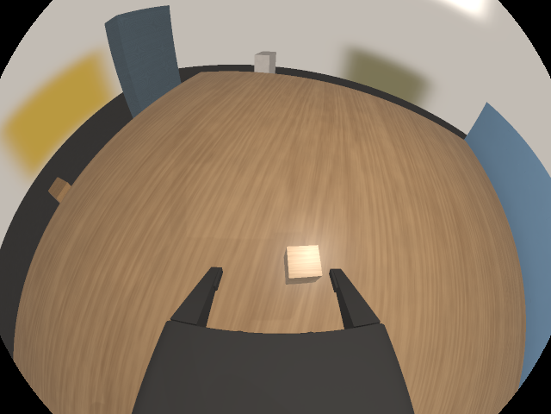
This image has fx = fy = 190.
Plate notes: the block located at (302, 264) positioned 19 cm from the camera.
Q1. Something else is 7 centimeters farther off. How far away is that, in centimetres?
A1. 26 centimeters.

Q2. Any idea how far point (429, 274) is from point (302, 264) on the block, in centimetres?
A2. About 21.9 centimeters.

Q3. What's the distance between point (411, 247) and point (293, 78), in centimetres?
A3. About 67.6 centimeters.

